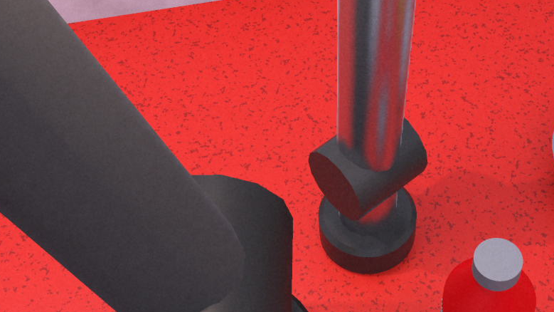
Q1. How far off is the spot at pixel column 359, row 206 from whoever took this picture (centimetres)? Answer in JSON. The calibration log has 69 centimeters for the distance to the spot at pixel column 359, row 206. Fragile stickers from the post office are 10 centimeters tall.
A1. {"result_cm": 69}

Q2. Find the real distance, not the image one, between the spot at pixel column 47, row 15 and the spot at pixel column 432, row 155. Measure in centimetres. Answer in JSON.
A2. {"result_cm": 49}

